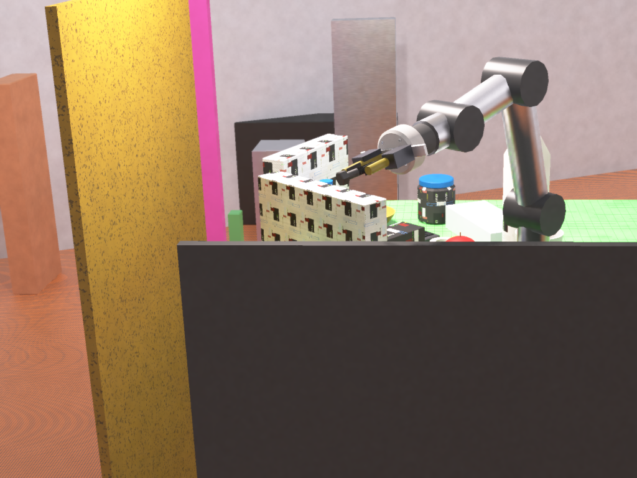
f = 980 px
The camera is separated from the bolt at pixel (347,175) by 1.38 m.
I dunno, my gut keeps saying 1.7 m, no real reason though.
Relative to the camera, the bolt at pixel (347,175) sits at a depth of 1.38 m.
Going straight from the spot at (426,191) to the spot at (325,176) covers 0.23 m.
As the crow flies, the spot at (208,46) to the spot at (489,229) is 1.71 m.
